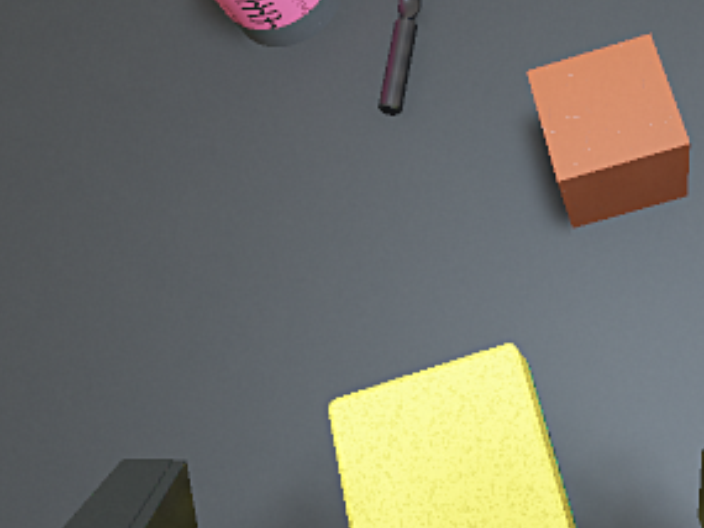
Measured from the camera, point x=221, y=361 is 35.2 cm away.
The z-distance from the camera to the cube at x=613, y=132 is 27 cm.
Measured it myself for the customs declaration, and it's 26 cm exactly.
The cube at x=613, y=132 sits 26 cm from the camera.
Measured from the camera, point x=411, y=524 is 26.3 cm away.
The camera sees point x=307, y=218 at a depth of 34.6 cm.
